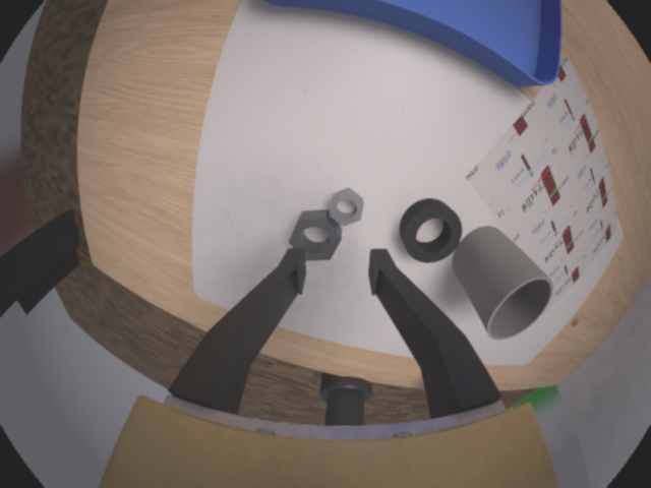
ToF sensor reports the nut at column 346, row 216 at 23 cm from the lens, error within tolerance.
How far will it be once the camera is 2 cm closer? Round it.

21 cm.

